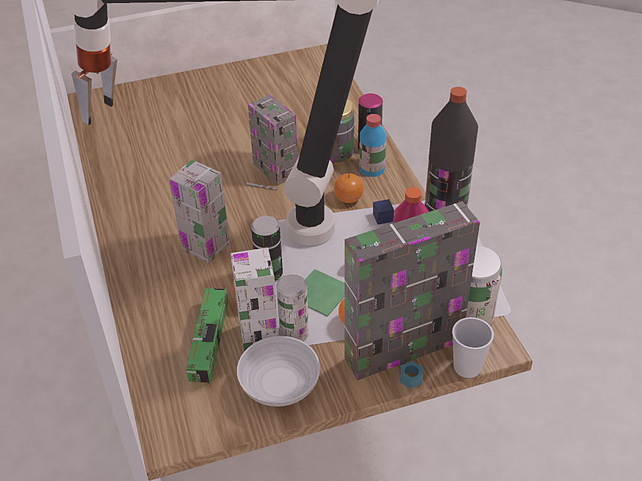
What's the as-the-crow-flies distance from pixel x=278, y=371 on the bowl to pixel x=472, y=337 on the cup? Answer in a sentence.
Pixel x=278, y=371 on the bowl and pixel x=472, y=337 on the cup are 0.34 m apart.
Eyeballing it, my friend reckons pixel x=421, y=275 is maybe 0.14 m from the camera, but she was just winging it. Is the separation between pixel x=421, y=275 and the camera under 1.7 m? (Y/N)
Y
